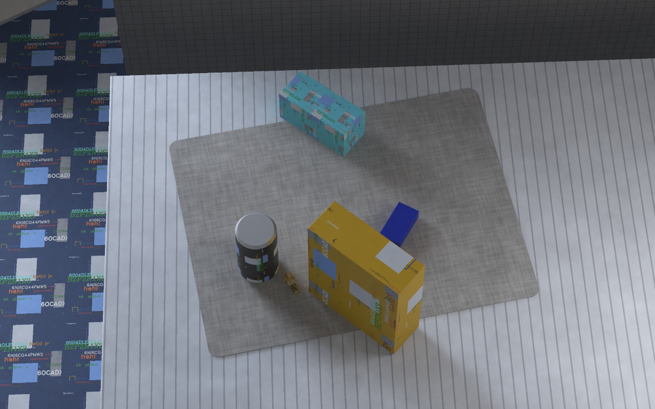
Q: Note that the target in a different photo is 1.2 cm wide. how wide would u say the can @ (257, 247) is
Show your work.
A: Depth ~ 261.4 cm
Opposite edges: (236, 249), (277, 246)
Size in pixels = sqrt((277 - 236)**2 + (249 - 246)**2) = 41 px
Focal length ~ 1660 px
Real size = depth * size in pixels / focal length = 261.4 * 41 / 1660 = 6.5 cm
